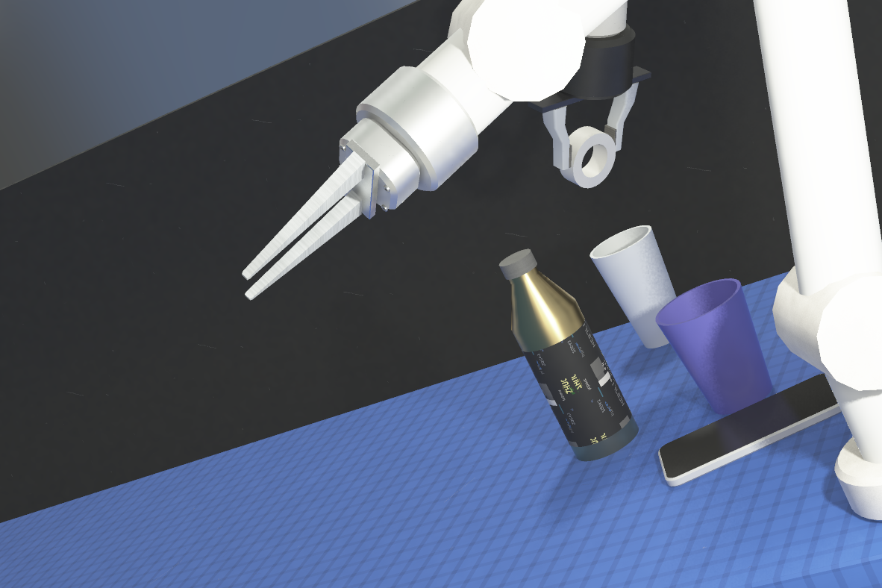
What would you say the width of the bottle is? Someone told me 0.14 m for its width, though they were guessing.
Maybe 0.06 m.

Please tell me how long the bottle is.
My estimate is 0.19 m.

